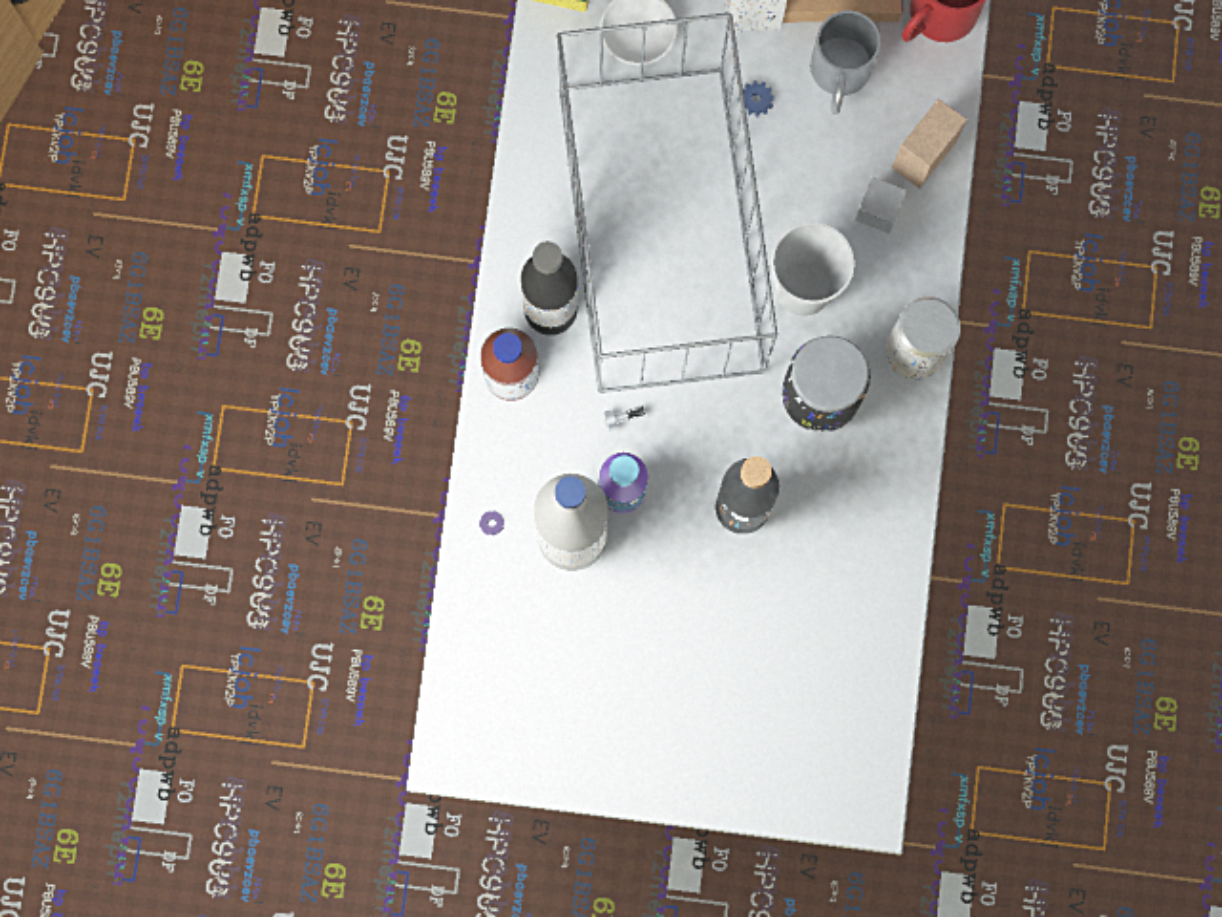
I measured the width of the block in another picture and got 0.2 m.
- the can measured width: 0.06 m.
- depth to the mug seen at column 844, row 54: 2.8 m.
